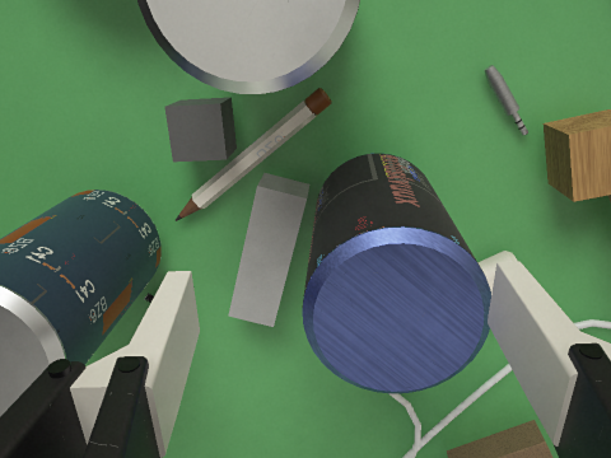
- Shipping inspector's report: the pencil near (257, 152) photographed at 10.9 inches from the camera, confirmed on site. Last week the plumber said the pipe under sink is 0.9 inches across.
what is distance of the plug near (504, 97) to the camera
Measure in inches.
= 10.3
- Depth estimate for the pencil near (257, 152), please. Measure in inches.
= 10.9
